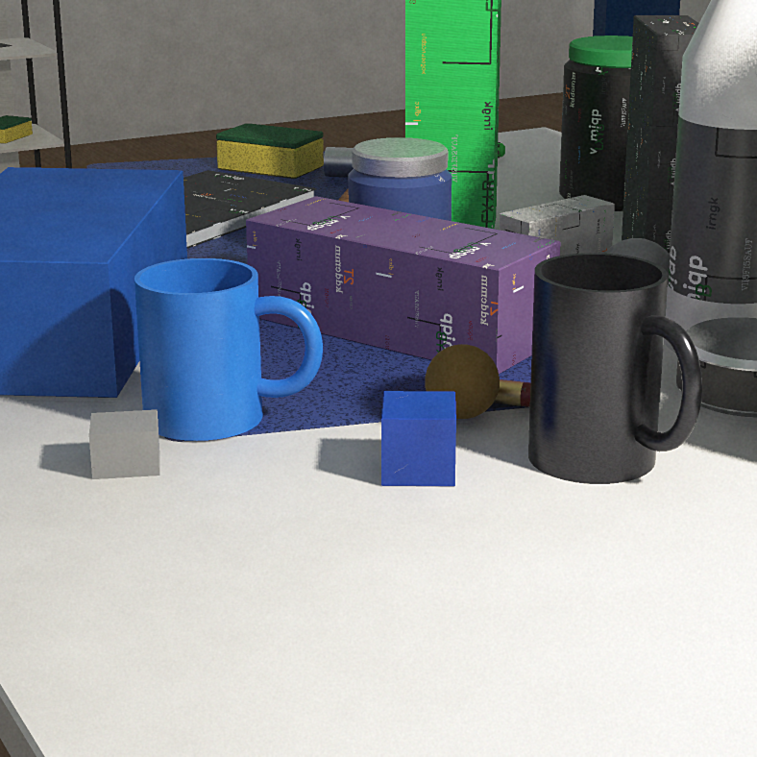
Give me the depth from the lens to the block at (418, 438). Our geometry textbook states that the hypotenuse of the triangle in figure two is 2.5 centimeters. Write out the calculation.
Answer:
Real size: about 3.8 cm
Edge pixels: (381, 439), (455, 439)
Apparent size = 455 - 381 = 74 px
Focal length: about 1540 px
Depth = focal length * real size / apparent size = 1540 * 3.8 / 74 = 79.1 cm
